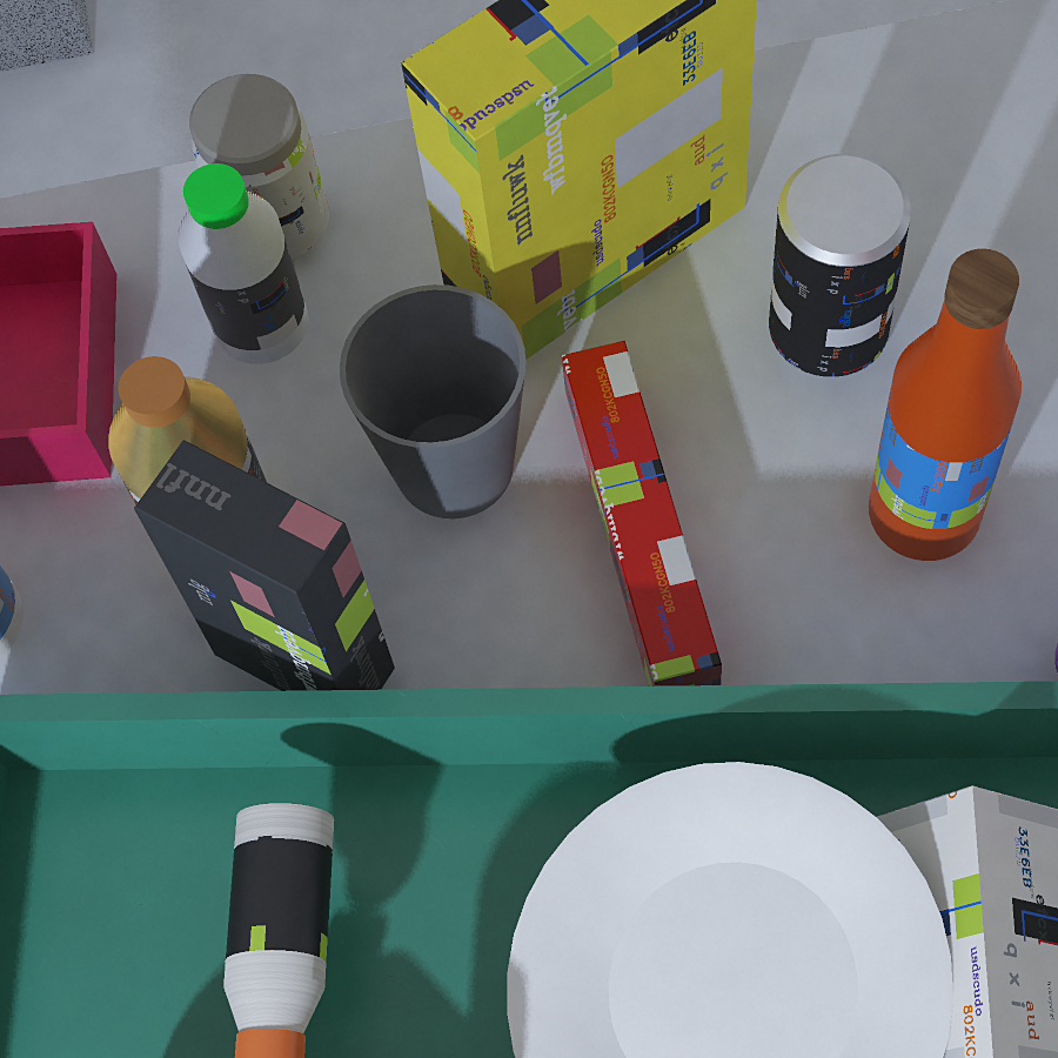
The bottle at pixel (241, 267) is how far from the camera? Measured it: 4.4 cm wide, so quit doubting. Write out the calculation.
Actual size = 4.4 cm, as given
Endpoints: (192, 278), (287, 248)
Apparent size = sqrt((287 - 192)**2 + (278 - 248)**2) = 100 px
Focal length ~ 2090 px
Depth = focal length * actual size / apparent size = 2090 * 4.4 / 100 = 92.0 cm
